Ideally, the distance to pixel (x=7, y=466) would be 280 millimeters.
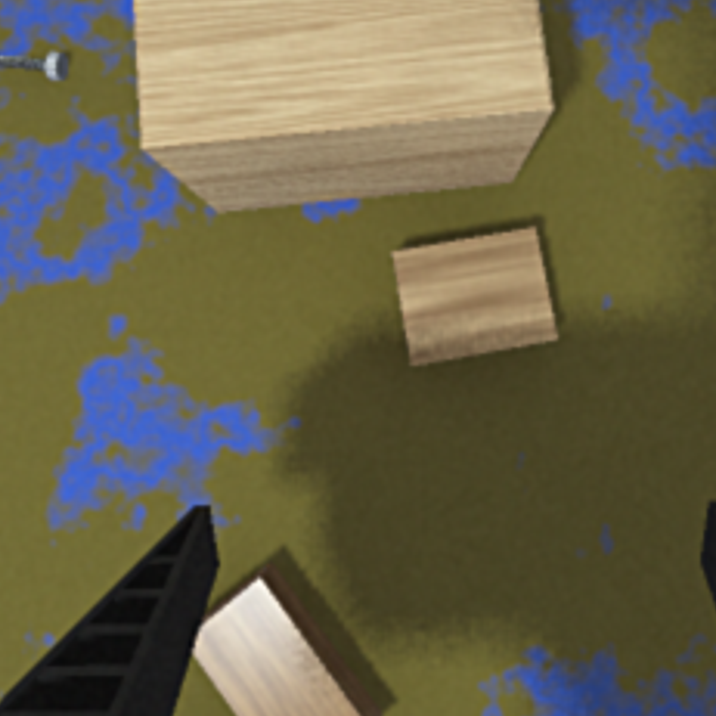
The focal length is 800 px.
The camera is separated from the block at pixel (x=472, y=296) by 246 millimeters.
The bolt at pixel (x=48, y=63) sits 266 millimeters from the camera.
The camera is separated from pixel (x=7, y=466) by 275 millimeters.
